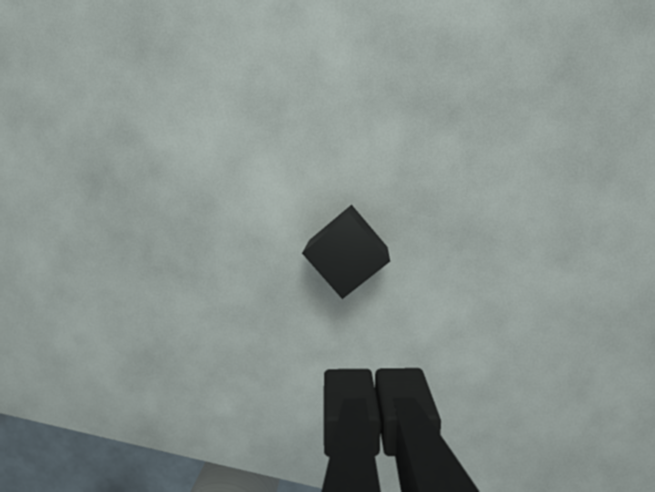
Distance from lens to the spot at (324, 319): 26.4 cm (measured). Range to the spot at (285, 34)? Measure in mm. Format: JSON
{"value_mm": 231}
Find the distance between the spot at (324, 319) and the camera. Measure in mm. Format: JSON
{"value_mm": 264}
